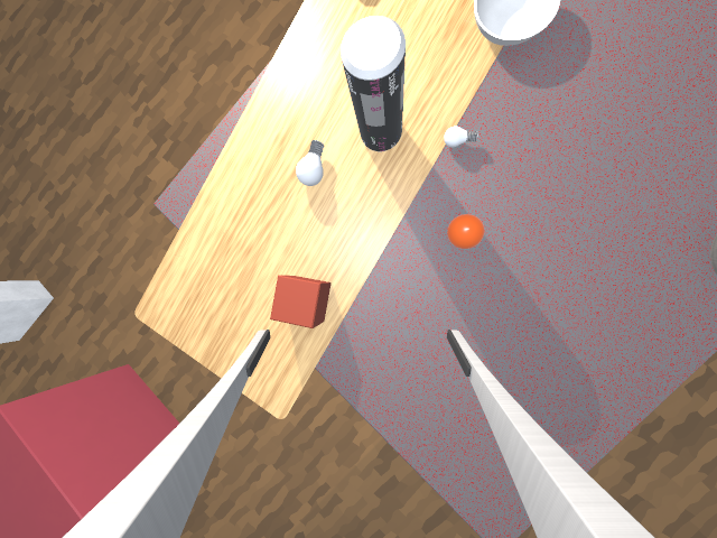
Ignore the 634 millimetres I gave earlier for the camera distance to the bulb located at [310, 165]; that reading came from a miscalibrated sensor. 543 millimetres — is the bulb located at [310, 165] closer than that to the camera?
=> yes
